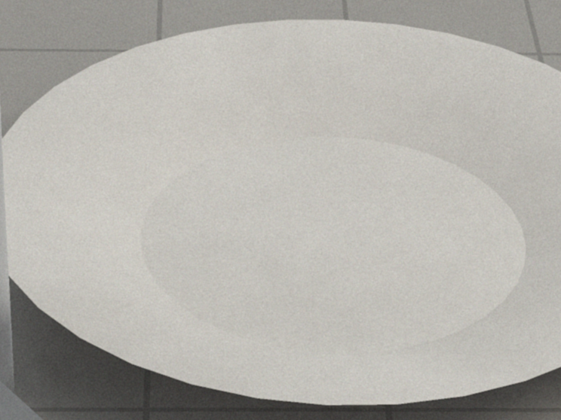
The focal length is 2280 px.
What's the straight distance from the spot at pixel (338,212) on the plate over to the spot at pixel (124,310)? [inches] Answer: Roughly 2.5in in a straight line.
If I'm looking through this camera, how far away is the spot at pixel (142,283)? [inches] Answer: Estimated at 17.8in.
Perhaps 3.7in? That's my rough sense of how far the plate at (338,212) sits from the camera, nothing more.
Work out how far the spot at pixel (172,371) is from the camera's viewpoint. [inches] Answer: It's roughly 16.2in from the lens.
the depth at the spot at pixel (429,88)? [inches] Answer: Maybe 20in.
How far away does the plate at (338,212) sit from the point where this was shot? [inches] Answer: The depth is 18.9in.
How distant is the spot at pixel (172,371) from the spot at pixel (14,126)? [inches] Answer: Around 3.6in, point to point.
